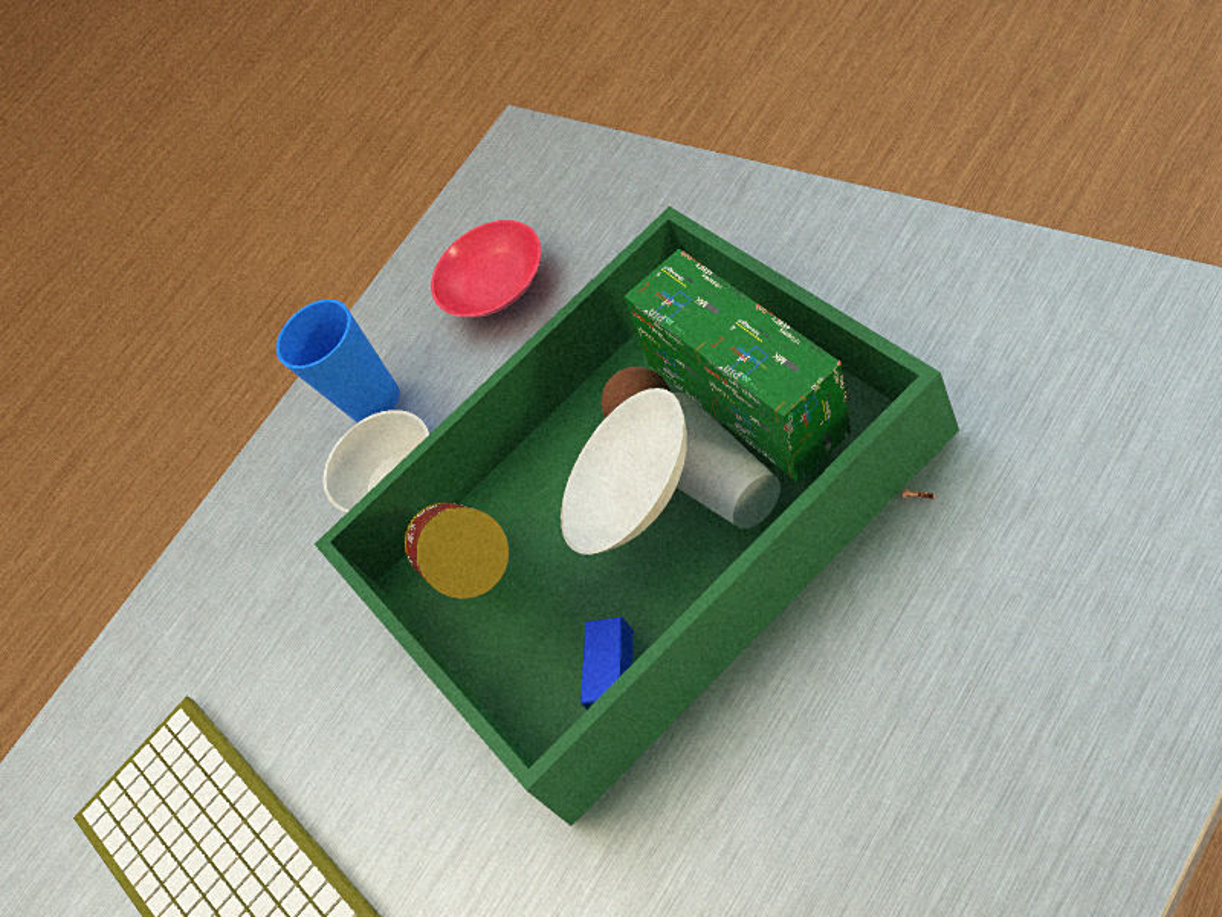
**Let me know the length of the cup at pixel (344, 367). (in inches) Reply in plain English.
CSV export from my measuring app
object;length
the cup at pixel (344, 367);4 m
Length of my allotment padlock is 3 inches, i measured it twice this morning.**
It looks closer to 4 inches, so I'd double-check that 4 m.

